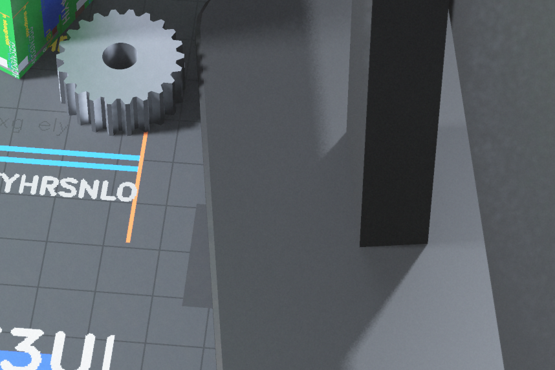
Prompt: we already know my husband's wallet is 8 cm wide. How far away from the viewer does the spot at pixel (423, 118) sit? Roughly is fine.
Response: 83 cm.

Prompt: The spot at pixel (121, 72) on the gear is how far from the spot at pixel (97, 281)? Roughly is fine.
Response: 9 cm.

